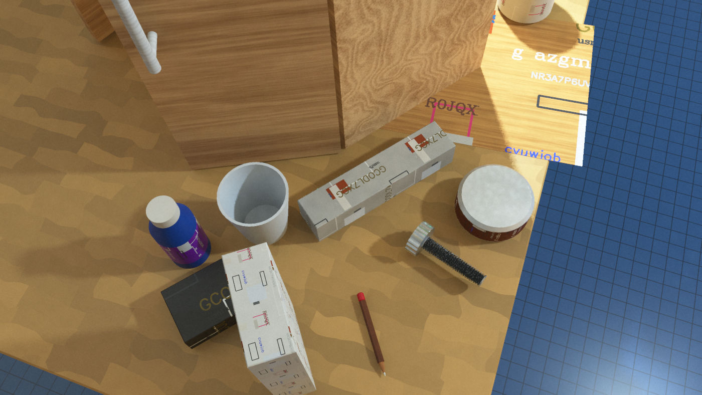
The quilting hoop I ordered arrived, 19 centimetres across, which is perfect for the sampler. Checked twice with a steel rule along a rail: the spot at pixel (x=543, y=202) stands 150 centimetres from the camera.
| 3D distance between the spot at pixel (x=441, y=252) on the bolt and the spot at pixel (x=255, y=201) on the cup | 21.2 centimetres |
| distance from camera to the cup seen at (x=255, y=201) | 67.5 centimetres |
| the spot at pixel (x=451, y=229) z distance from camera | 66.6 centimetres |
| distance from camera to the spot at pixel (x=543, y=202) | 150 centimetres |
